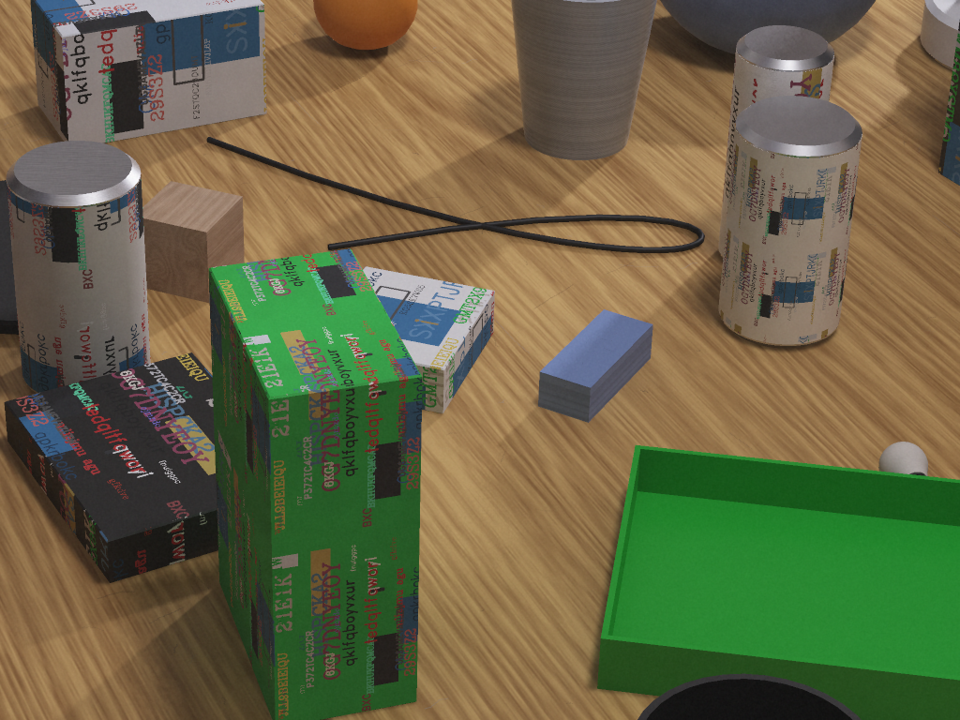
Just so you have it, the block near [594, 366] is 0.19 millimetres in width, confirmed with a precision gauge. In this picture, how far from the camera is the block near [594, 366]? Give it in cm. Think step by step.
0.19 millimetres can't be right, so I'll go by the picture.
Physical span ~ 3.5 cm
Edges: (571, 341), (619, 389)
Span in pixels = sqrt((619 - 571)**2 + (389 - 341)**2) = 68 px
Focal length ~ 2500 px
Depth = focal length * physical span / span in pixels = 2500 * 3.5 / 68 = 128.7 cm
